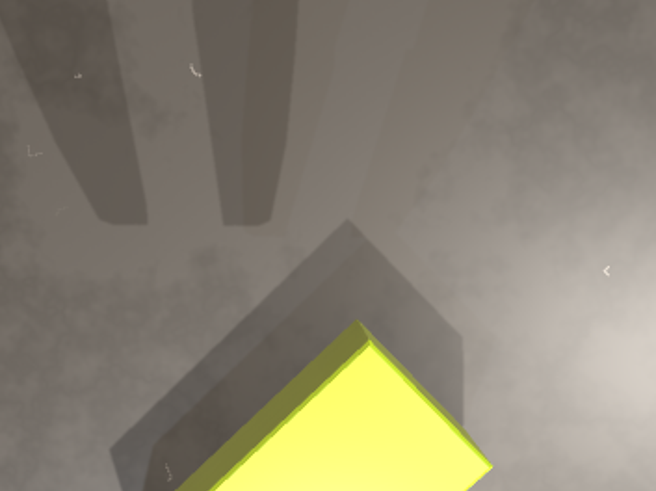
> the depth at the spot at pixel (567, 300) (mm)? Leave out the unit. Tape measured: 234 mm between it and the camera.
234
